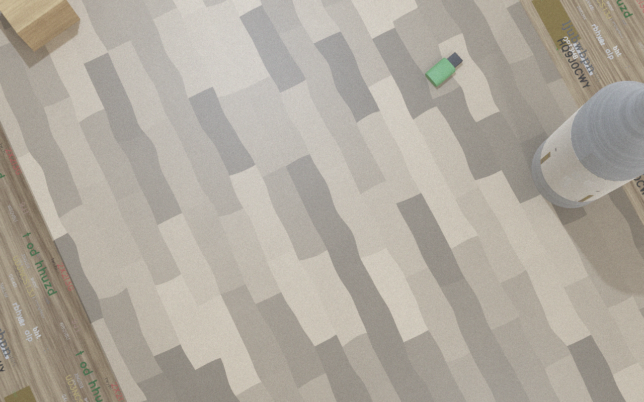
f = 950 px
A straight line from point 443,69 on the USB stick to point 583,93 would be 100 cm long.
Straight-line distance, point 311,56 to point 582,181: 30 cm.
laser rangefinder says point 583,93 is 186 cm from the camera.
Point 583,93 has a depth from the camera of 186 cm.
